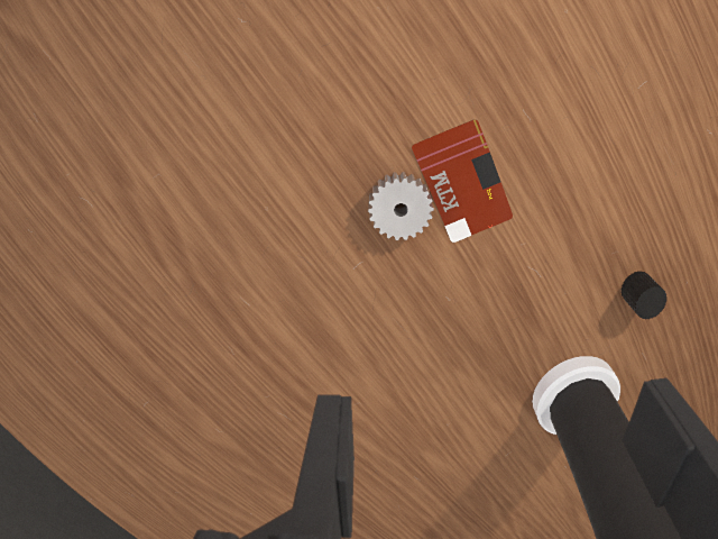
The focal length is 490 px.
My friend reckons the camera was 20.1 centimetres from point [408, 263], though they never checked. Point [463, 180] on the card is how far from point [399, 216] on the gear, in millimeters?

Around 58 millimetres.

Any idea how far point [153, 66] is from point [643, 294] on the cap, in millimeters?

Around 439 millimetres.

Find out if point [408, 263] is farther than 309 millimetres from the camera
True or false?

True.

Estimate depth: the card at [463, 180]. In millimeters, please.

Around 368 millimetres.

